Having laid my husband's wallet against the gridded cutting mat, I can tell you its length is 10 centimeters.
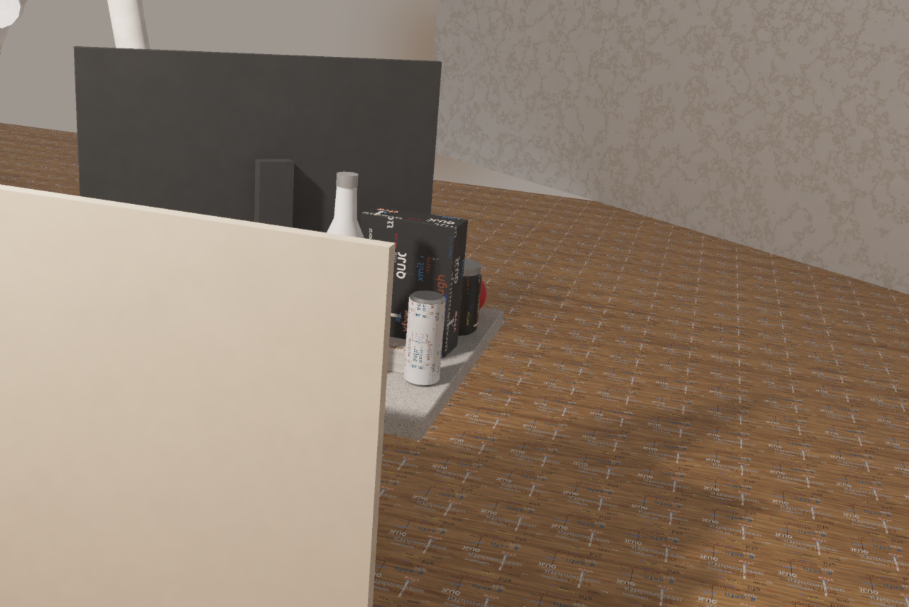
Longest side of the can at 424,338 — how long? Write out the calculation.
Distance from the camera ≈ 142.7 cm
Edge pixels: (420, 386), (428, 290)
Size in pixels = √((428 − 420)² + (386 − 290)²) = 96 px
Focal length ≈ 980 px
Physical size = distance from the camera × size in pixels / focal length = 142.7 × 96 / 980 = 14.0 cm
